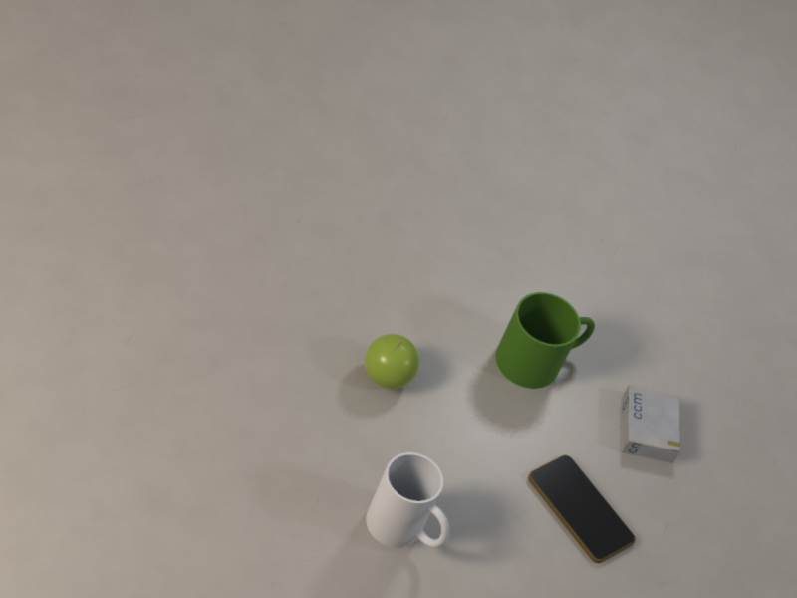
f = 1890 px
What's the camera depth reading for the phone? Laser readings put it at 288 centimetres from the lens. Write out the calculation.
Depth = 288.0 cm, as given
Answer: 288.0 cm
